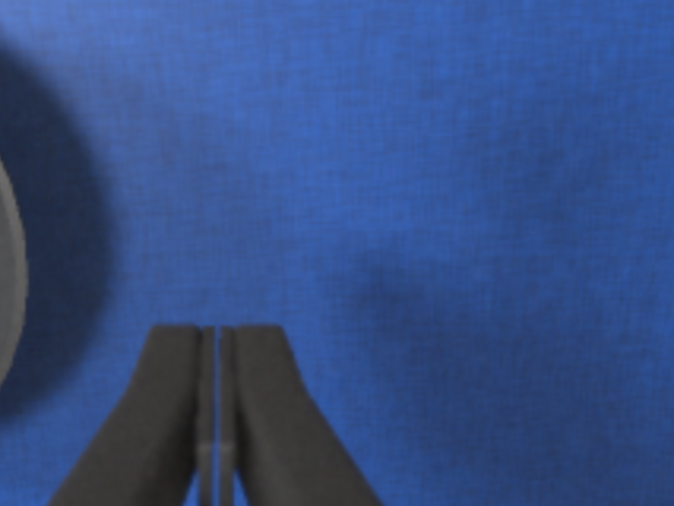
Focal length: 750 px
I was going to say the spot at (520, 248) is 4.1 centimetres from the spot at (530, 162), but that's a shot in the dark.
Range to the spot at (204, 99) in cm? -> ~25.5 centimetres.
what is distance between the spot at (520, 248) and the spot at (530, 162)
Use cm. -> ~3.2 centimetres.
